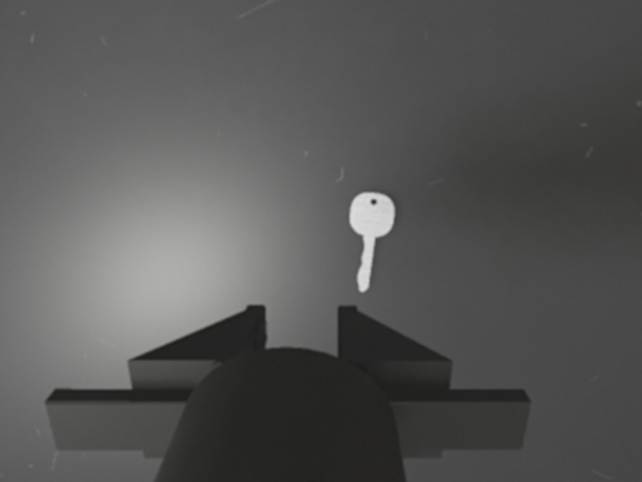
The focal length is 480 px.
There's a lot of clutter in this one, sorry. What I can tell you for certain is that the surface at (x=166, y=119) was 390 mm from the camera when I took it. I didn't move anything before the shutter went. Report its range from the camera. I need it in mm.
390 mm

